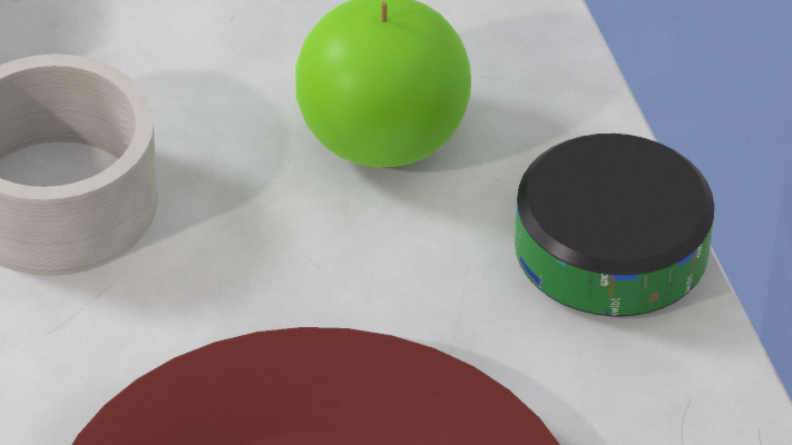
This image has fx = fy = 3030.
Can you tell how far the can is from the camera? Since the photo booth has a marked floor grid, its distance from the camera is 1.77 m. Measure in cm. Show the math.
Depth = 177.0 cm, as given
Answer: 177.0 cm
